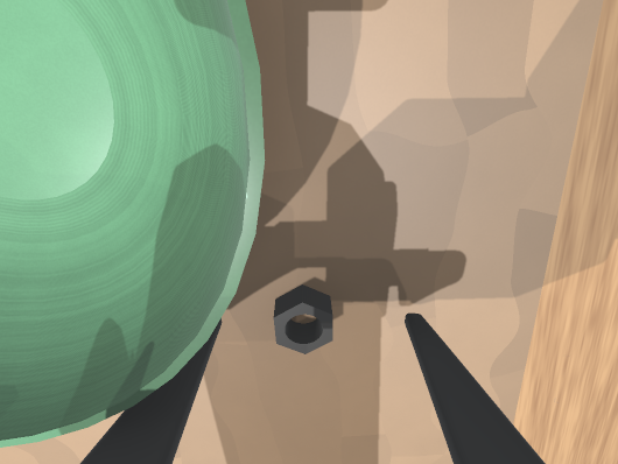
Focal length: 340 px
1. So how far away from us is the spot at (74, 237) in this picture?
13.7cm
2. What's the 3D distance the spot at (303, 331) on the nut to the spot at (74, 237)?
10.4cm
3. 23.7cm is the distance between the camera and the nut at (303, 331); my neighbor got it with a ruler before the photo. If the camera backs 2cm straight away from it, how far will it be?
25.7cm
